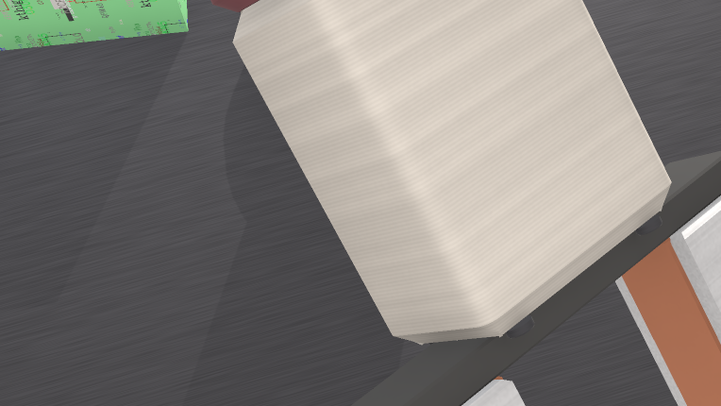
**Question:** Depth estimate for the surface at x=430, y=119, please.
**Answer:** 21 cm

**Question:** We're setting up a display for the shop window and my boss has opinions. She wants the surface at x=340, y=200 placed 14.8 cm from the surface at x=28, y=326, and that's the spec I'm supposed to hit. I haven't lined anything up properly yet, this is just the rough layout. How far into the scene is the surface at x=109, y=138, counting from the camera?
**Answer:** 72.1 cm

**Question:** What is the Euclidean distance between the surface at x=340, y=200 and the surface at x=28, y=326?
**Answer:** 48.9 cm

